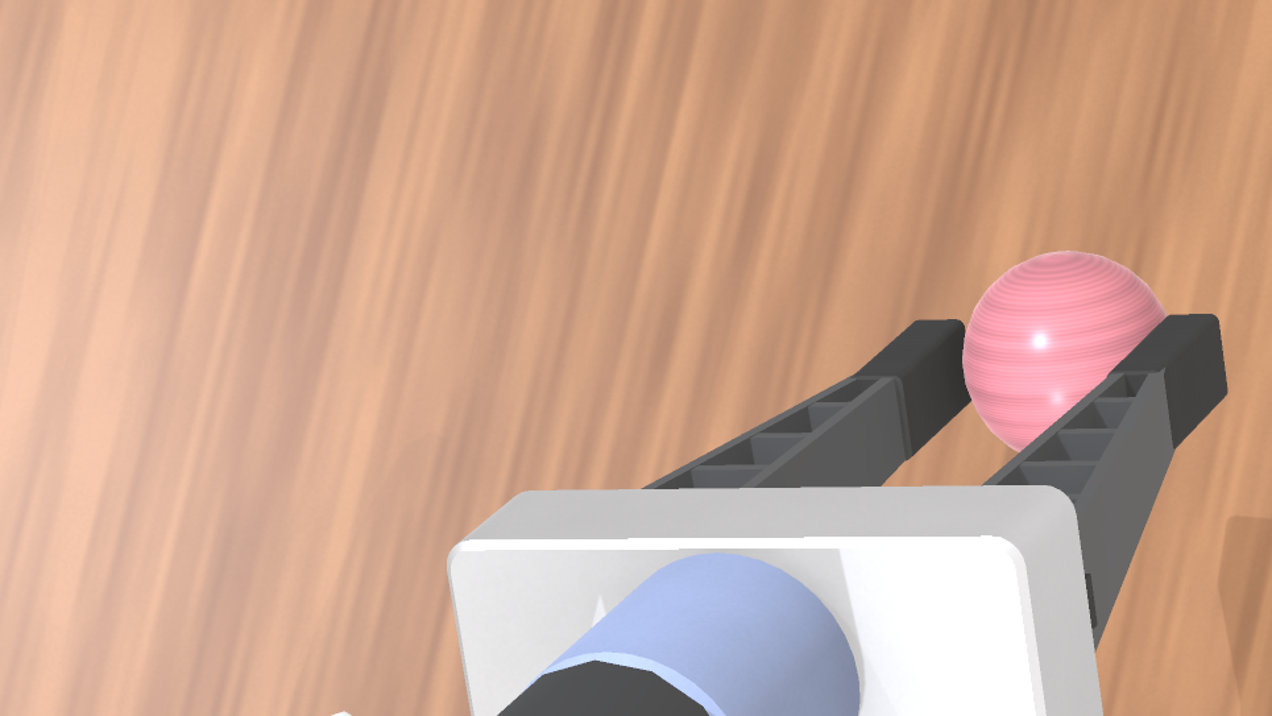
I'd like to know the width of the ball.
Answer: about 0.035 m
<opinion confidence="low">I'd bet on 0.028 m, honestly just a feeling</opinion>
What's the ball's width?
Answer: about 0.035 m
